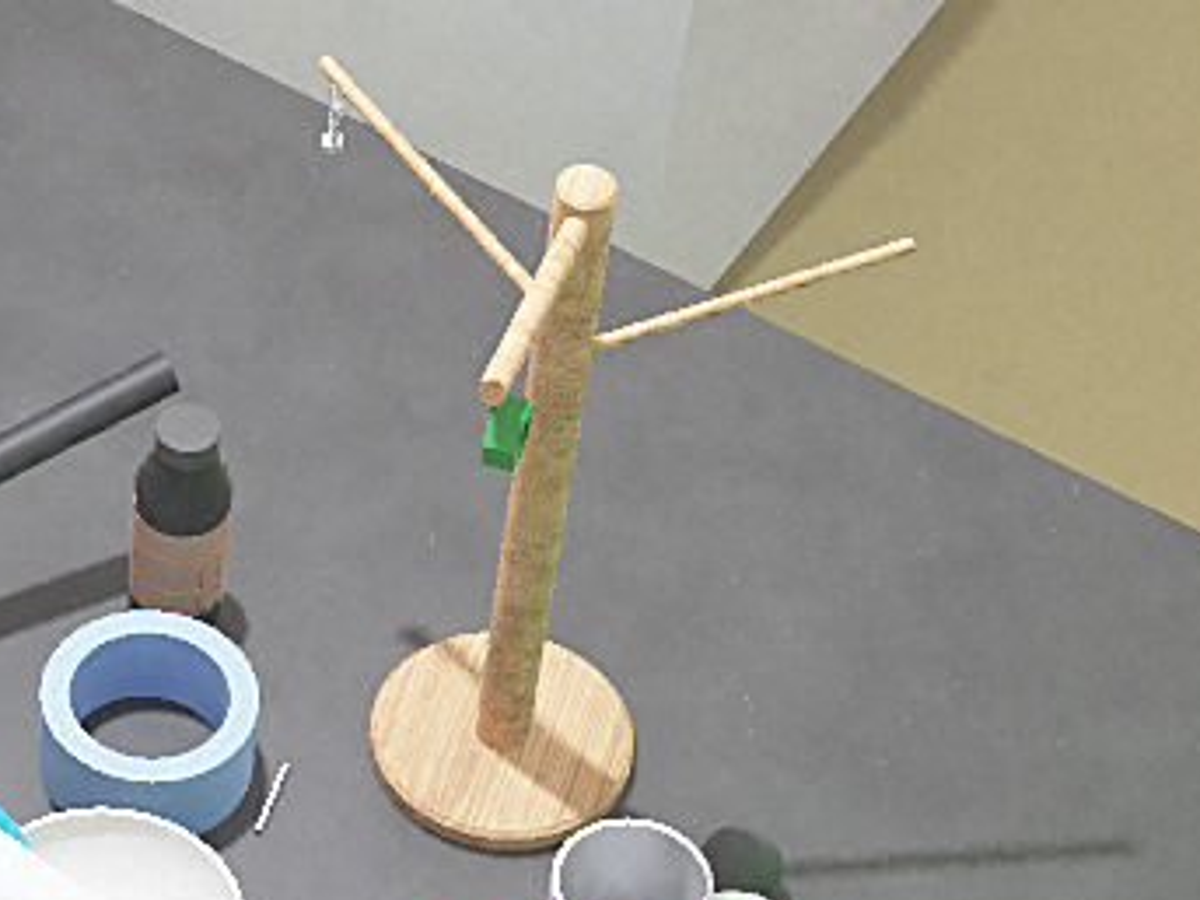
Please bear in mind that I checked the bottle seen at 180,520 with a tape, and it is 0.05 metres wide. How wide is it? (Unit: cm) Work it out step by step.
True size = 5.0 cm (given)
No estimate is needed, so the answer is 5.0 cm.
